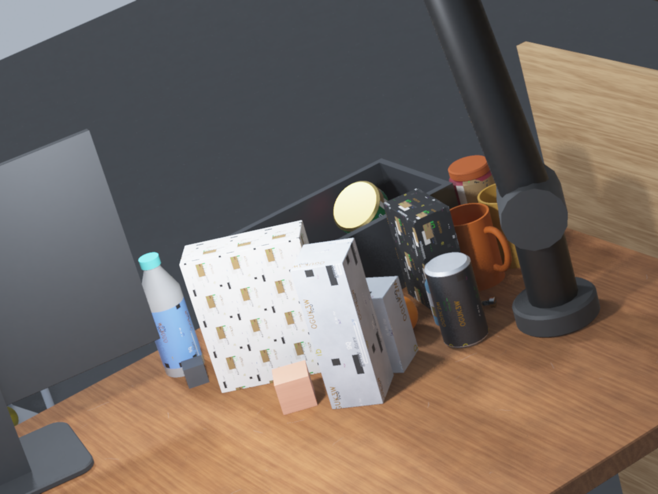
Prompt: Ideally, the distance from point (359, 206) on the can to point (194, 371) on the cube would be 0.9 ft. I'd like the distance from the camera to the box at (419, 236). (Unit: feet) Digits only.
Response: 9

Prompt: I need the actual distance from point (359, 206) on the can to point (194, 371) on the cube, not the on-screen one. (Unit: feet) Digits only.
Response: 1.2

